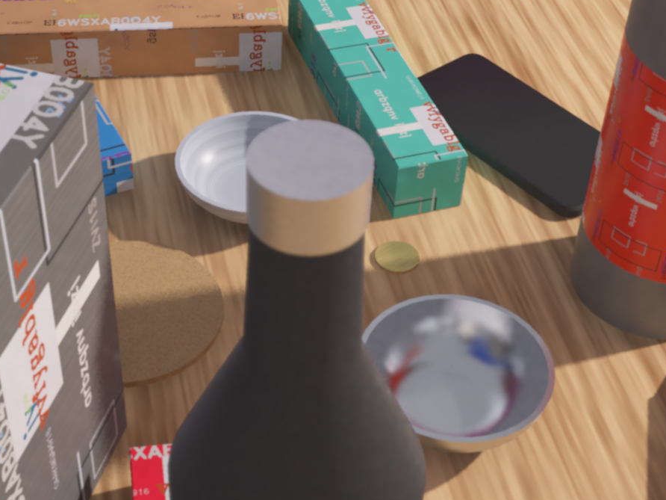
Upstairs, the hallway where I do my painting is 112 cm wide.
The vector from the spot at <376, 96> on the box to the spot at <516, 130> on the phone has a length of 9 cm.
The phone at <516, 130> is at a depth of 80 cm.
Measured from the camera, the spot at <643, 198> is 64 cm away.
